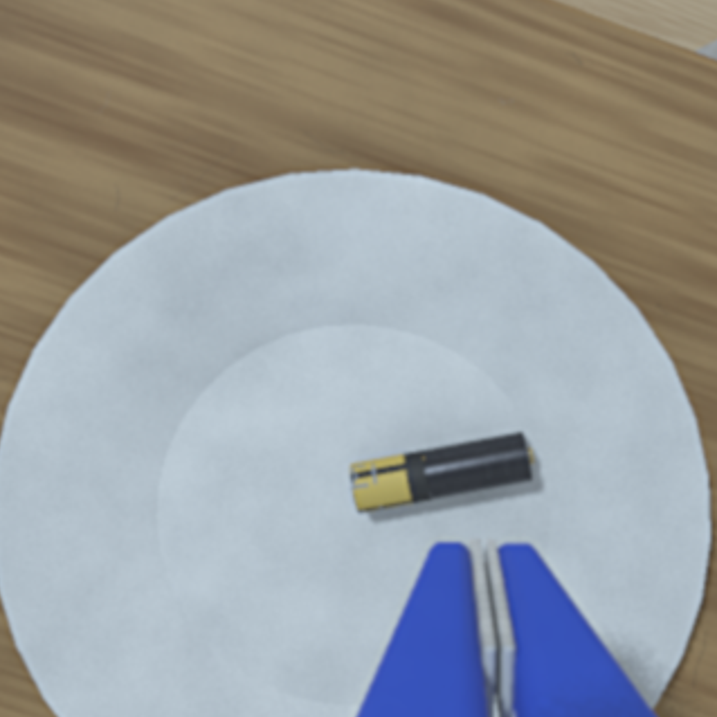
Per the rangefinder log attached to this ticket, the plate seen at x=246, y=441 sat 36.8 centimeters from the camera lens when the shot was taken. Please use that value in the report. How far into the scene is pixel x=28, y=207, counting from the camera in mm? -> 363 millimetres
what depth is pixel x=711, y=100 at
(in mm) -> 341 millimetres
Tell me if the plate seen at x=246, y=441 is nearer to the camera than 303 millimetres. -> no
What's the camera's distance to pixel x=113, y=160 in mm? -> 358 millimetres
